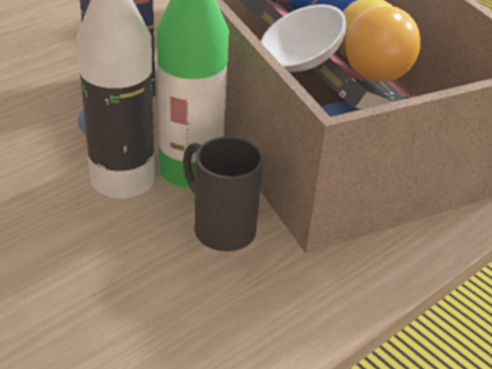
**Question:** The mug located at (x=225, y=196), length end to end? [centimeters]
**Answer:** Looks like 12.1 centimetres.

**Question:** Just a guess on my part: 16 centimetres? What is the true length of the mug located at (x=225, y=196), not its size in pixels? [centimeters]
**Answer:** It's about 12.1 centimetres long.

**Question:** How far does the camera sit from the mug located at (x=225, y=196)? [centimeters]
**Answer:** The mug located at (x=225, y=196) sits about 77.8 centimetres away.

